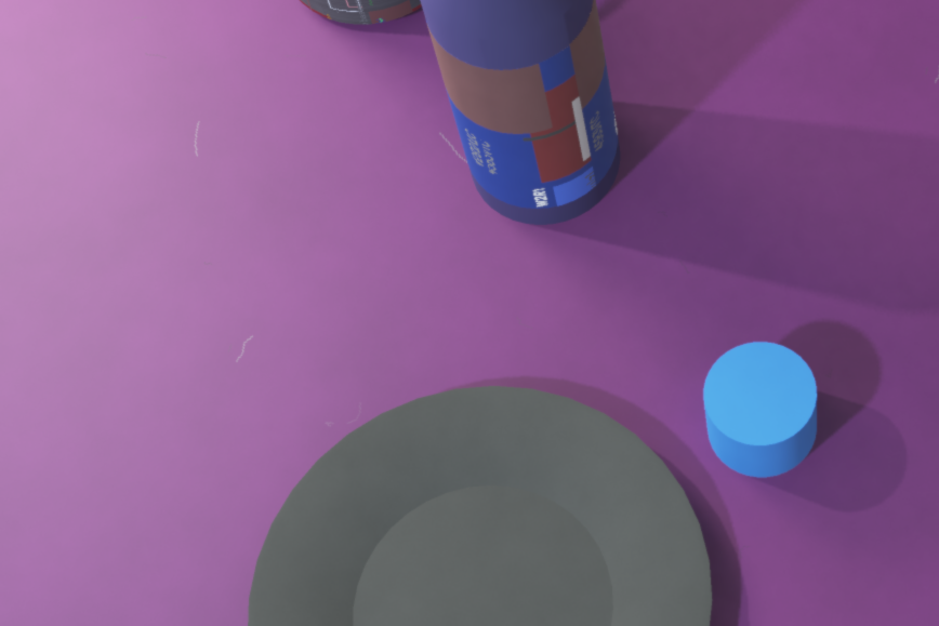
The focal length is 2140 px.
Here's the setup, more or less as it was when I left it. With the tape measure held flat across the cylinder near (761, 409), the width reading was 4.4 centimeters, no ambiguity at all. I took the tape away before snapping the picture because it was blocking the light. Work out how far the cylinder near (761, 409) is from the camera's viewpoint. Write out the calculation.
True size ≈ 4.4 cm (given)
Edge pixels: (705, 409), (816, 409)
Size in pixels = 816 - 705 = 111 px
Distance = focal length · true size / size in pixels = 2140 · 4.4 / 111 = 84.8 cm
